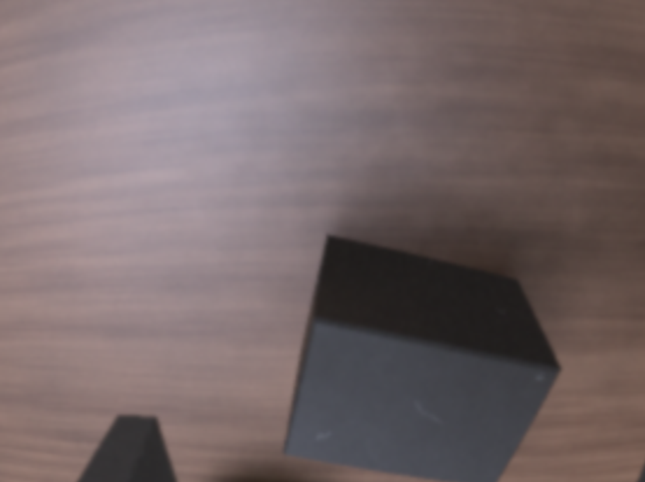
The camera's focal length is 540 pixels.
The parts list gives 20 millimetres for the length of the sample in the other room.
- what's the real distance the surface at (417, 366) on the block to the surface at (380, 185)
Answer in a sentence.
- The 3D distance between the surface at (417, 366) on the block and the surface at (380, 185) comes to 50 millimetres.
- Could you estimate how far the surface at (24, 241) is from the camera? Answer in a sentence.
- Along the camera's viewing axis, the surface at (24, 241) is 148 millimetres out.
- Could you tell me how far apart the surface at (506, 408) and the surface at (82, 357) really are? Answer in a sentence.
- In the real scene, the surface at (506, 408) and the surface at (82, 357) are separated by 132 millimetres, point to point.
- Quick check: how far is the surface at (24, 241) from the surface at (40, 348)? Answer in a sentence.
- Going straight from the surface at (24, 241) to the surface at (40, 348) covers 40 millimetres.
